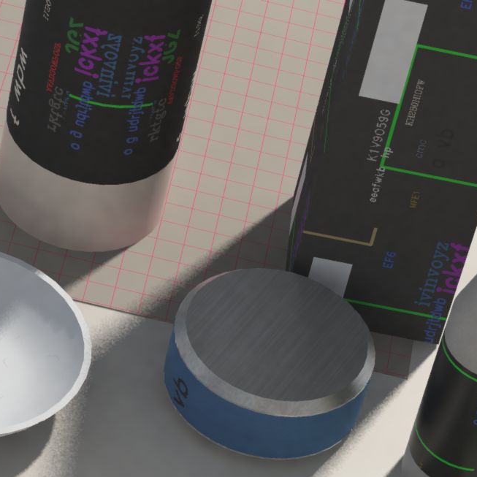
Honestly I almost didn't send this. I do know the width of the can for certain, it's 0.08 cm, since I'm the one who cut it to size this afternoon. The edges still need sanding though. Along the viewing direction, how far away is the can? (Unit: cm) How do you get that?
0.08 cm can't be right, so I'll go by the picture.
True size ≈ 8.4 cm
Edges: (171, 333), (365, 393)
Size in the image = sqrt((365 - 171)^2 + (393 - 333)^2) = 203 px
Focal length ≈ 3130 px
Depth = focal length * true size / size in the image = 3130 * 8.4 / 203 = 129.5 cm
